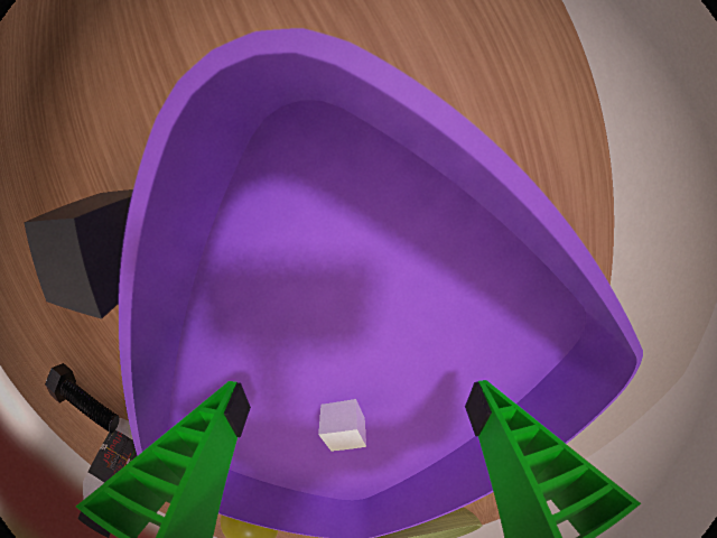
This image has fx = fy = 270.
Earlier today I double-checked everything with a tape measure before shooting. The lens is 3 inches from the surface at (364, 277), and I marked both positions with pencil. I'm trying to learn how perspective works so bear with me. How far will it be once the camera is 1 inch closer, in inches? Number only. 2
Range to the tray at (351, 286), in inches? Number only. 3
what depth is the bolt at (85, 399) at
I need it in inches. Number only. 4
